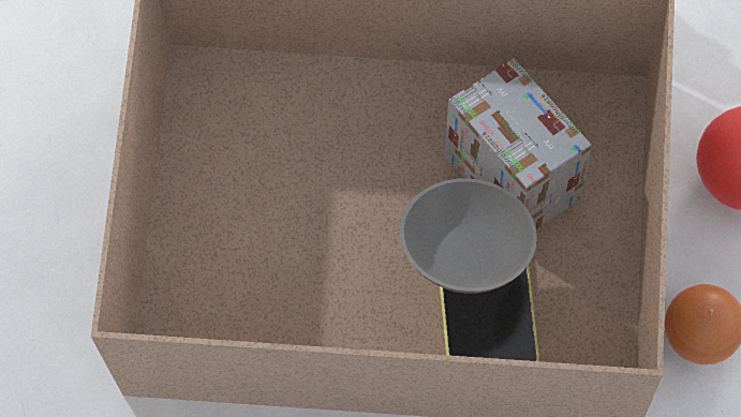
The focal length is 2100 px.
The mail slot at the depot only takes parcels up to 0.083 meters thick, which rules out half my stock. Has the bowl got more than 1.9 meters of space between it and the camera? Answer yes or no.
No
